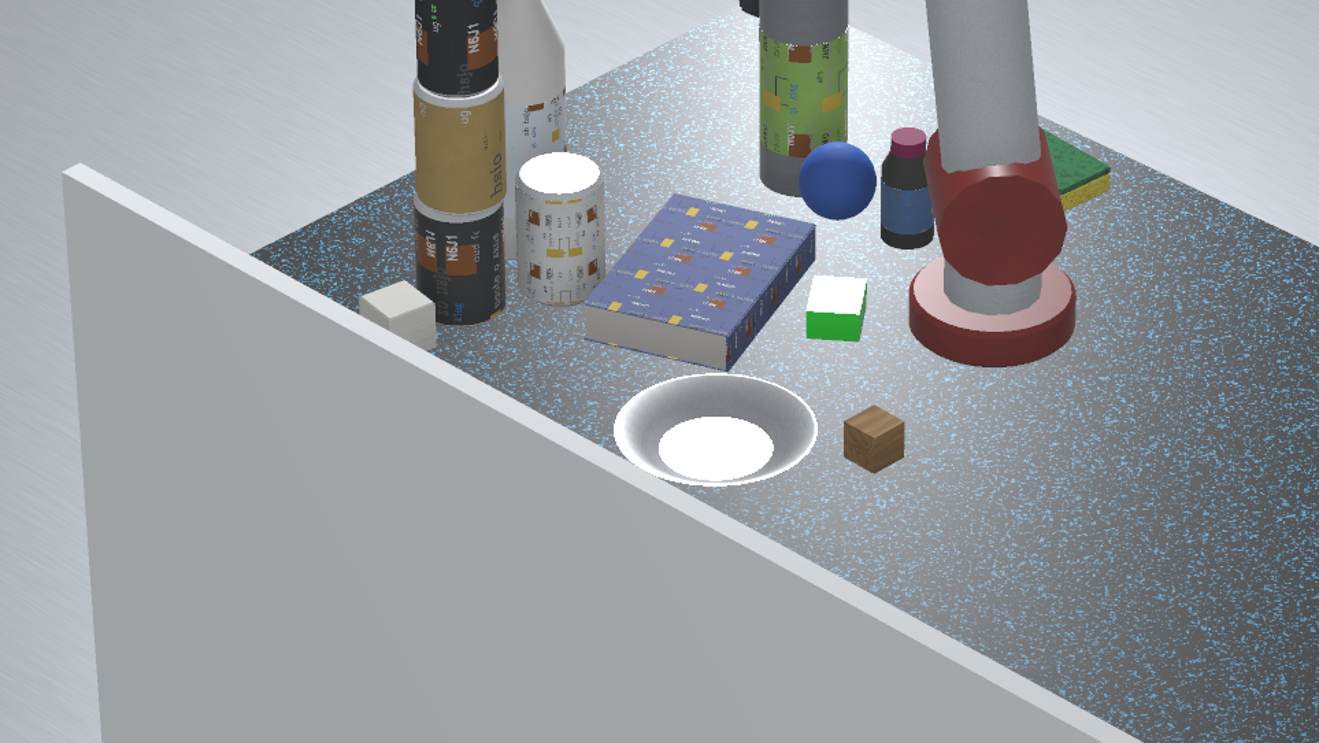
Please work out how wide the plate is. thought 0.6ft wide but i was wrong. Probably around 0.5ft.
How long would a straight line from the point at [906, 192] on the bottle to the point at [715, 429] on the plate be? 1.1ft or so.
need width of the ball About 0.2ft across.
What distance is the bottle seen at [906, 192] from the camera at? 16.5ft, roughly.
